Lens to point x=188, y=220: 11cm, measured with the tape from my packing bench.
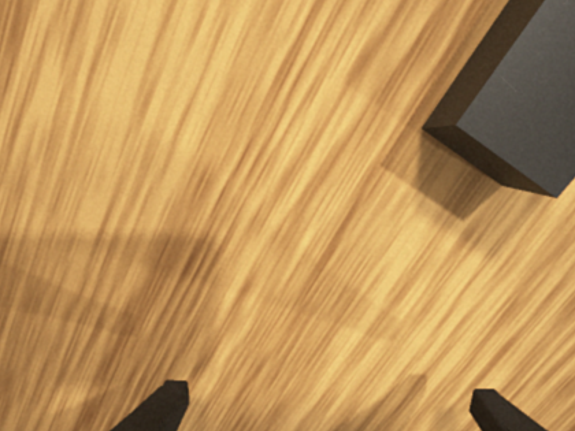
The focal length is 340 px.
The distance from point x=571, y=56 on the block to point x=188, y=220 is 10.4cm.
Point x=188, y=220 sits 11cm from the camera.
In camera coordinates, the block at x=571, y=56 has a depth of 7.5cm.
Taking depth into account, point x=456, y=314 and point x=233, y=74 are 10.4cm apart.
